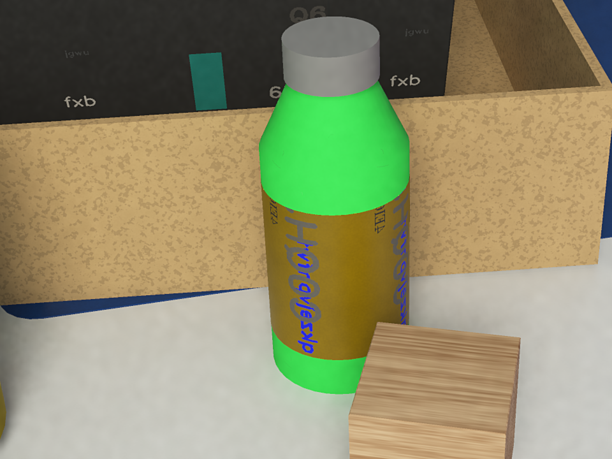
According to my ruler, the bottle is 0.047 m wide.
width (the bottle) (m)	0.047
